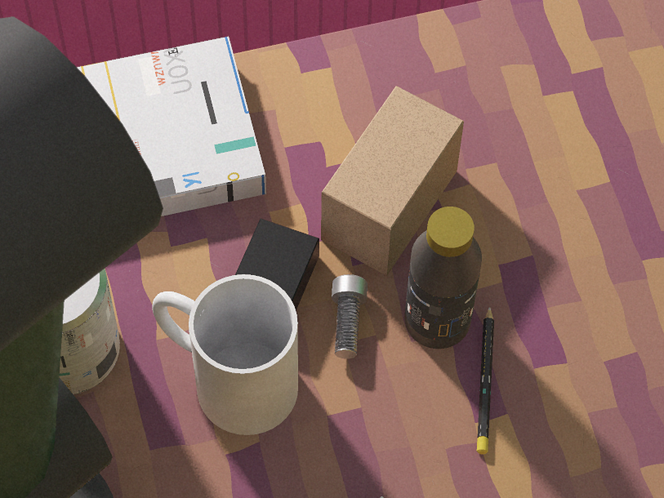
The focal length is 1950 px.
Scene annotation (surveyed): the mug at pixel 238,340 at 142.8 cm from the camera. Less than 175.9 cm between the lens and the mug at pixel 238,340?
Yes

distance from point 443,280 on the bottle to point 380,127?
Approximately 15 cm

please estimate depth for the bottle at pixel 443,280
Approximately 134.3 cm

